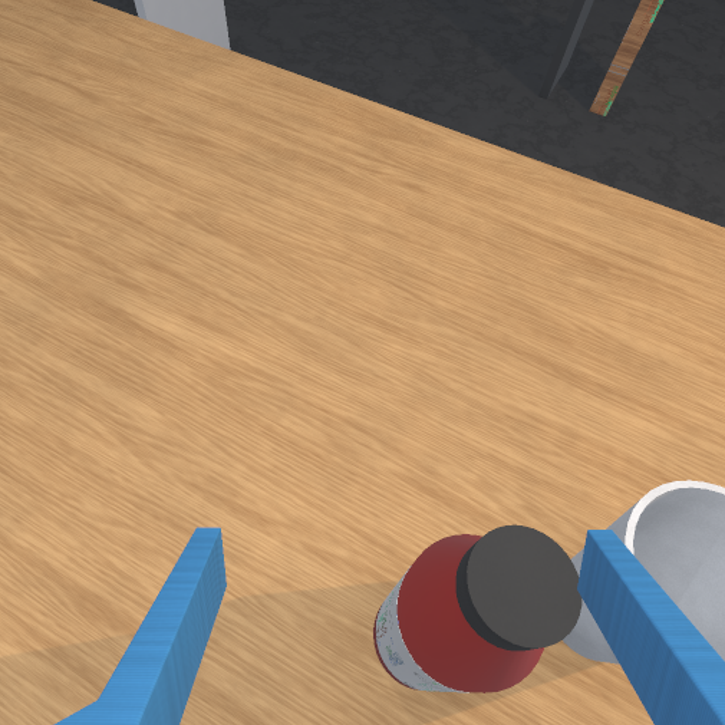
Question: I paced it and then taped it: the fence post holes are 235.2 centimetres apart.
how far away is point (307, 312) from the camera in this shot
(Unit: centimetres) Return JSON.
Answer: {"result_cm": 37.6}

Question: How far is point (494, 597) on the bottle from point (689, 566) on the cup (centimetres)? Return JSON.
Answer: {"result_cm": 16.8}

